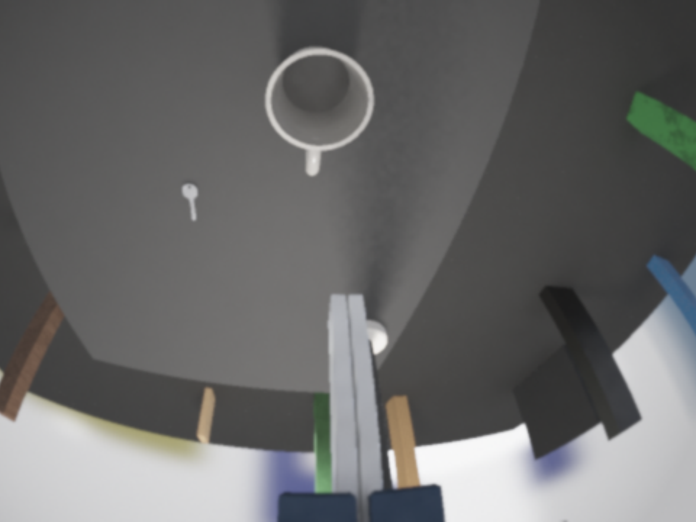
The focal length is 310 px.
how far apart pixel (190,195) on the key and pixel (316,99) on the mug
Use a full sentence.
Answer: The direct distance between pixel (190,195) on the key and pixel (316,99) on the mug works out to 0.177m.
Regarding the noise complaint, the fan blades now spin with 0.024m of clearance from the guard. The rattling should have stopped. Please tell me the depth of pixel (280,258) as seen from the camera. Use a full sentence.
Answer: Measured from the camera, pixel (280,258) is 0.394m away.
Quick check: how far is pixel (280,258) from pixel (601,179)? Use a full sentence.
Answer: A straight line from pixel (280,258) to pixel (601,179) would be 1.779m long.
